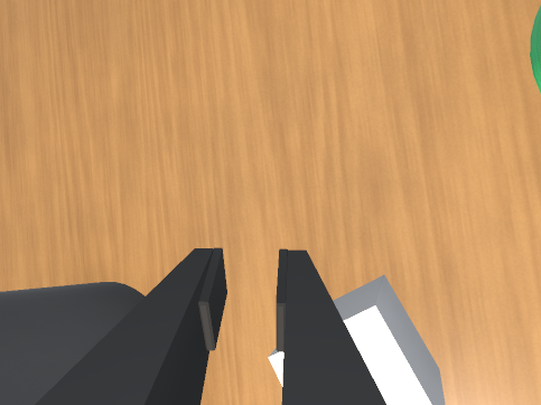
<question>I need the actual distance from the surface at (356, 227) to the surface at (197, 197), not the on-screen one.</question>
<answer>6.4 centimeters.</answer>
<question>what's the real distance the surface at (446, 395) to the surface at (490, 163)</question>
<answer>7.5 centimeters.</answer>
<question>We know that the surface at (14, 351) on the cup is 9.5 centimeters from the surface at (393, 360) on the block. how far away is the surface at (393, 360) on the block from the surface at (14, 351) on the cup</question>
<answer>9.5 centimeters.</answer>
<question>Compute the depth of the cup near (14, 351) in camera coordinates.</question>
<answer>9.8 centimeters.</answer>
